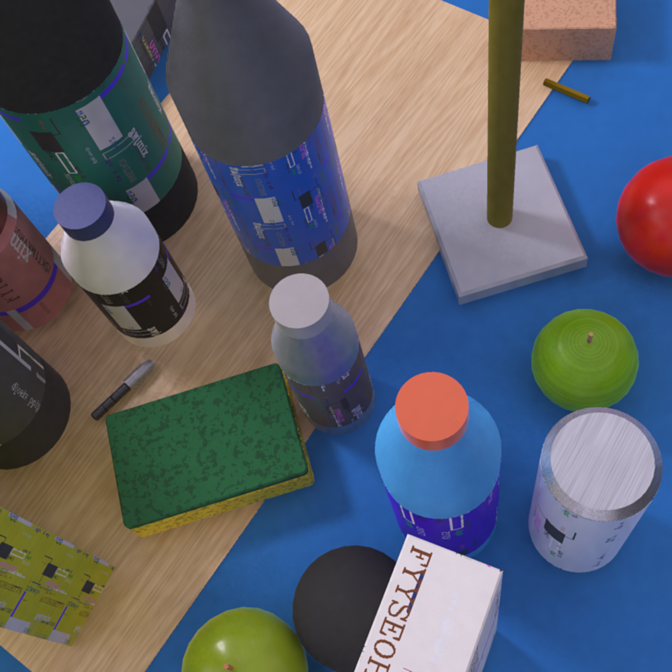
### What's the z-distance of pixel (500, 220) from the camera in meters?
0.598 m

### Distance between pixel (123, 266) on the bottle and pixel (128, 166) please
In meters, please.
0.077 m

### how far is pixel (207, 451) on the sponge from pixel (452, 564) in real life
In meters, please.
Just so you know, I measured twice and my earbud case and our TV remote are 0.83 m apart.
0.233 m

